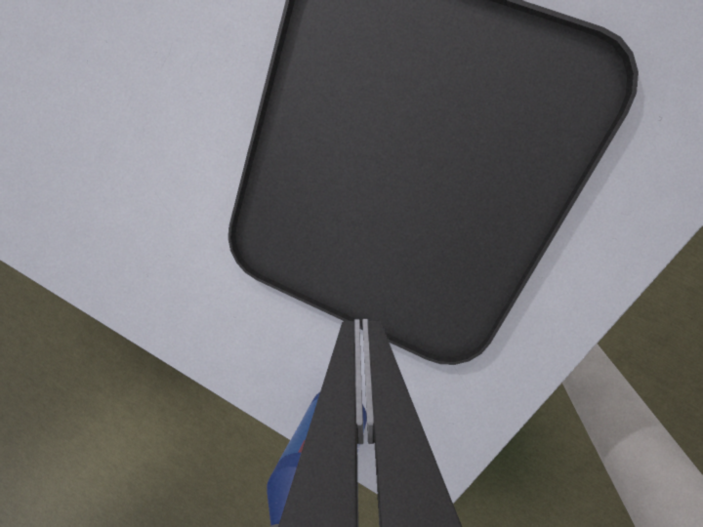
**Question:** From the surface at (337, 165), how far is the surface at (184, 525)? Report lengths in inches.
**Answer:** 92.4

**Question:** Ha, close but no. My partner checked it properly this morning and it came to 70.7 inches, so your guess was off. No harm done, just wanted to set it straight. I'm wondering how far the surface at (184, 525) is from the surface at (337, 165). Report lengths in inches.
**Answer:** 70.7

